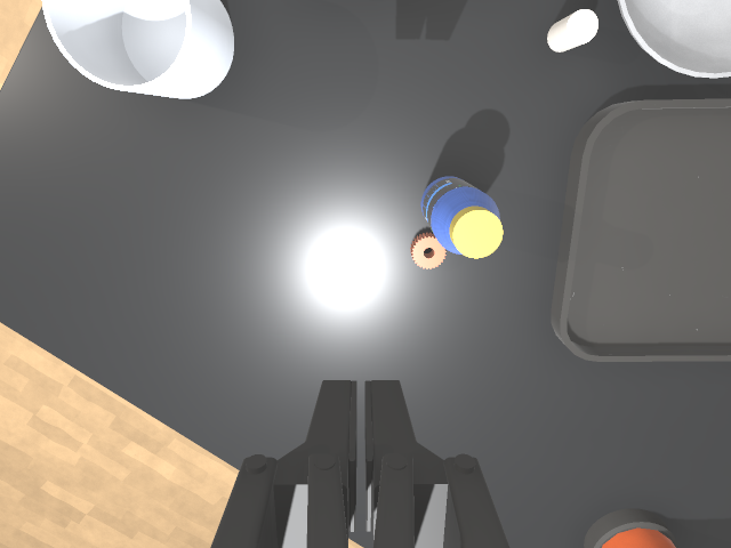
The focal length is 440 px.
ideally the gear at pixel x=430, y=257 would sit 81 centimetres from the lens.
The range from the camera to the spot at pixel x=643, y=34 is 31 centimetres.
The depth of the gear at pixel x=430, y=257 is 37 centimetres.
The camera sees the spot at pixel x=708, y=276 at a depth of 39 centimetres.
